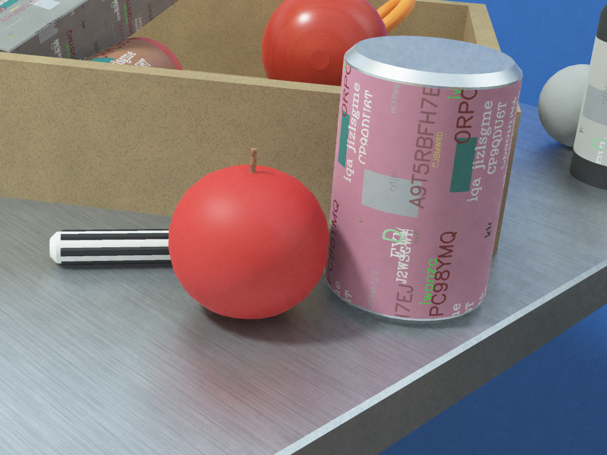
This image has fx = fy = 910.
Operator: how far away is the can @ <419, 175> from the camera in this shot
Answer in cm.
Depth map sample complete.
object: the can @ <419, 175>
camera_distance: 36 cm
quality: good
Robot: 36 cm
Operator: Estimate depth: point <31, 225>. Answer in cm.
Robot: about 45.6 cm
